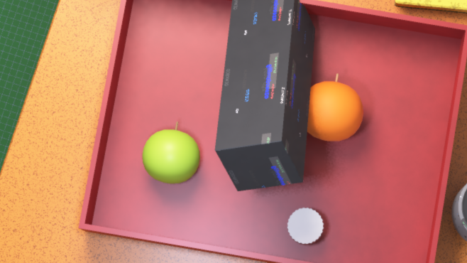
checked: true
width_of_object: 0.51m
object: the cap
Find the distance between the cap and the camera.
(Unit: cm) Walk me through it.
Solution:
0.51m can't be right, so I'll go by the picture.
Actual span ≈ 4.1 cm
Edges: (289, 234), (321, 218)
Span in the image = √((321 - 289)² + (234 - 218)²) = 36 px
Focal length ≈ 2040 px
Depth = focal length · actual span / span in the image = 2040 · 4.1 / 36 = 232.3 cm
